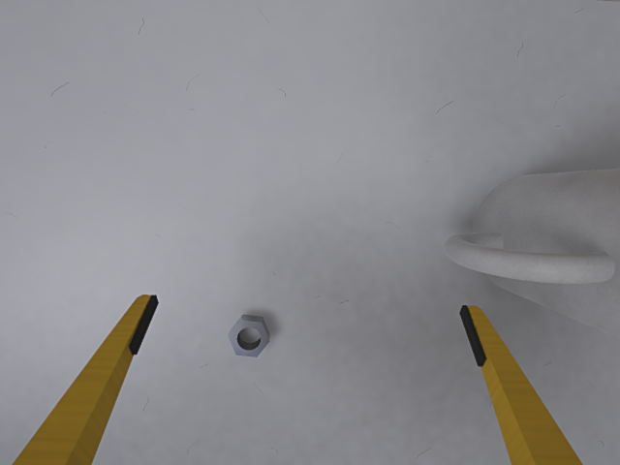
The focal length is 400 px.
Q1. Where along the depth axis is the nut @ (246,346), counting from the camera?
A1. 21.4 cm

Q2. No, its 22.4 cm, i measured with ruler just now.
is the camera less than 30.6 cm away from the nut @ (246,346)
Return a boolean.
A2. true

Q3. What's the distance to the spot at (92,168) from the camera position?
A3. 21.3 cm

